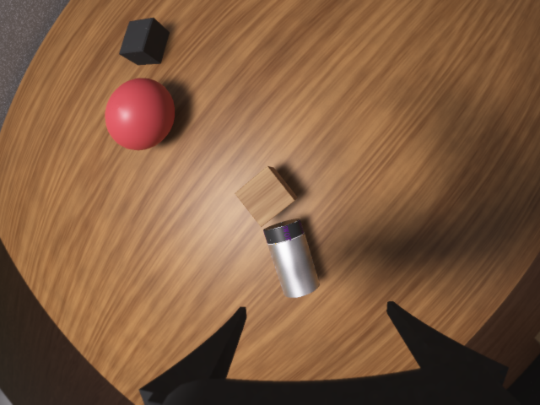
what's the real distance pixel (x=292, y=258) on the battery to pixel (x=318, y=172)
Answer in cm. Approximately 7.9 centimeters.
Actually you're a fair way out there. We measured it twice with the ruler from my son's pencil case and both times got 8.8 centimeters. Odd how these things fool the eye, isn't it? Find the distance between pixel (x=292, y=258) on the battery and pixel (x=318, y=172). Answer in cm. I'll go with the given 8.8 centimeters.
